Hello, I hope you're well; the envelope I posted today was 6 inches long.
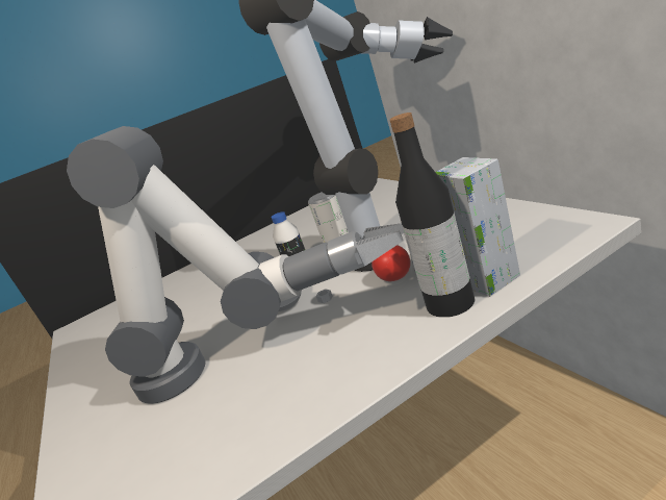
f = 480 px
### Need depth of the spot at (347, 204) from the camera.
35.7 inches.

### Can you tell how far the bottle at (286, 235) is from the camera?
39.4 inches.

